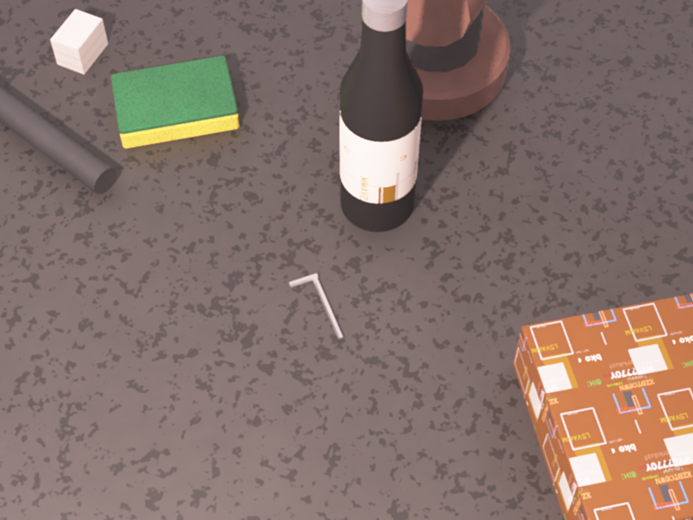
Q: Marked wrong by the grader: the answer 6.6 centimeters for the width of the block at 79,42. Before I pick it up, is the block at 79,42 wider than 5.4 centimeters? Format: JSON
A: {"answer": false}
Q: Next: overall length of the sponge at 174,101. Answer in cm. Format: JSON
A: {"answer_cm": 9.9}
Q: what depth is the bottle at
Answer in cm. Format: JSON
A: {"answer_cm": 85.4}
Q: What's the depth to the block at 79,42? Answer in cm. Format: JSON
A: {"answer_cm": 104.8}
